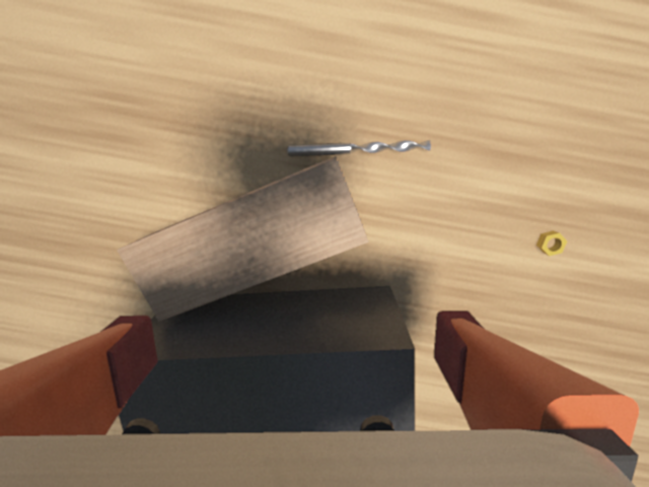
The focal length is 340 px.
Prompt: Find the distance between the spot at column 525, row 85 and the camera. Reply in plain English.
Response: Relative to the camera, the spot at column 525, row 85 sits at a depth of 140 millimetres.

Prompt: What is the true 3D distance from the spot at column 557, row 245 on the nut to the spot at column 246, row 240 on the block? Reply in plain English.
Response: The direct distance between the spot at column 557, row 245 on the nut and the spot at column 246, row 240 on the block works out to 137 millimetres.

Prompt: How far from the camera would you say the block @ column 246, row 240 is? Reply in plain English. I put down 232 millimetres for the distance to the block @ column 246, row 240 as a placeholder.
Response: The range from the camera to the block @ column 246, row 240 is 129 millimetres.

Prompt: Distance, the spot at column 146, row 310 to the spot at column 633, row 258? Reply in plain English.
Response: The Euclidean distance from the spot at column 146, row 310 to the spot at column 633, row 258 measures 234 millimetres.

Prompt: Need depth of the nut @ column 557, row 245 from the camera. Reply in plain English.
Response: The range from the camera to the nut @ column 557, row 245 is 155 millimetres.

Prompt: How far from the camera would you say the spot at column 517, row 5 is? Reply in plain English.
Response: The spot at column 517, row 5 sits 132 millimetres from the camera.

